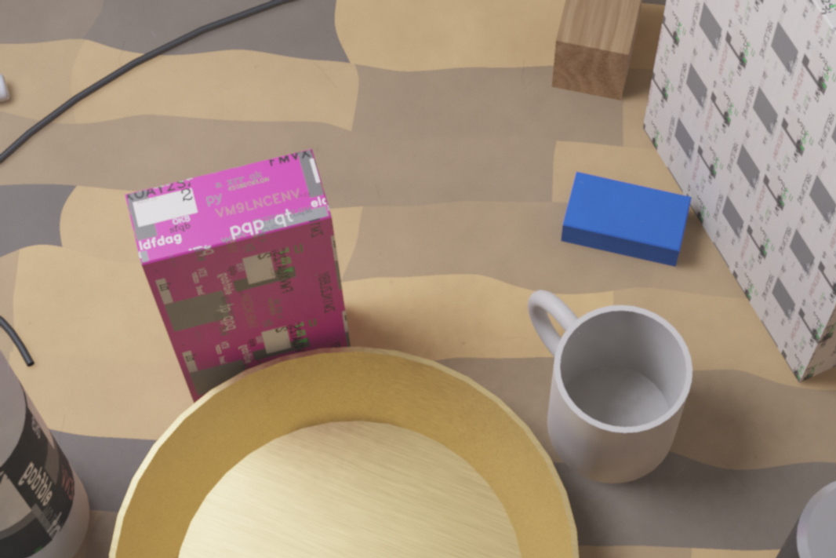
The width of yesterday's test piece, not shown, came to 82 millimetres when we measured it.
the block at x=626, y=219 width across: 41 millimetres
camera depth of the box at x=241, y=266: 824 millimetres
